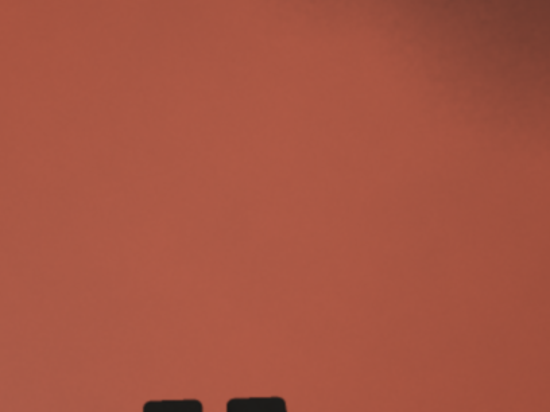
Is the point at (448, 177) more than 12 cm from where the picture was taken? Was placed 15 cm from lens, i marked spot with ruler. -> yes
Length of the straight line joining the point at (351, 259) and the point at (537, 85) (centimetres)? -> 4 cm
